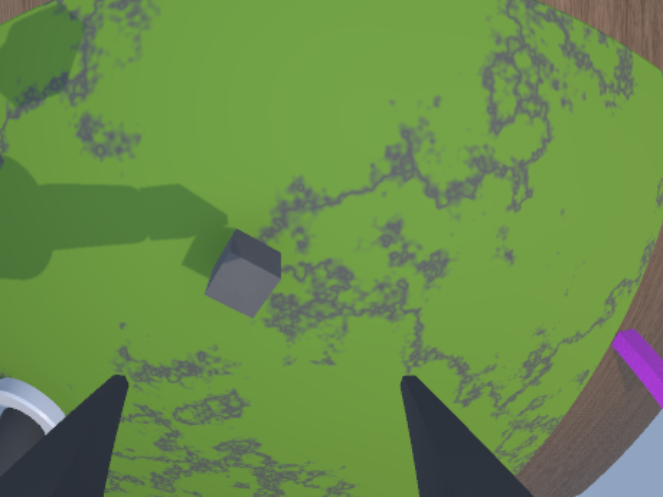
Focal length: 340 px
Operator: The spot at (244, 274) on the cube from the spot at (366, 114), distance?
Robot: My estimate is 3.8 inches.
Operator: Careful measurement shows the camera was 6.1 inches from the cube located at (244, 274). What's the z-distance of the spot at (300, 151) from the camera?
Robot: Depth: 6.3 inches.
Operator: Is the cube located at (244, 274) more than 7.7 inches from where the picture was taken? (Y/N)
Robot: N.
